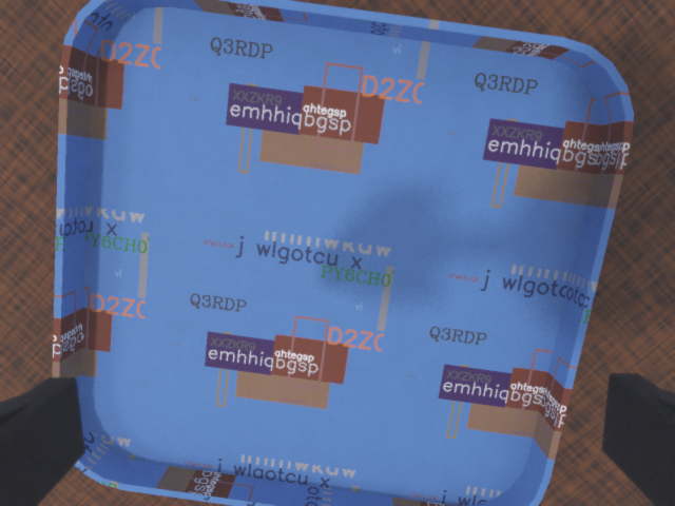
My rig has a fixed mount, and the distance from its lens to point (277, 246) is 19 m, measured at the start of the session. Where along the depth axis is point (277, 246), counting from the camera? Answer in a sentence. It looks closer to 18.9 cm, so I'd double-check that 19 m.
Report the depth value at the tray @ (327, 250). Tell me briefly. 18.9 cm, roughly.
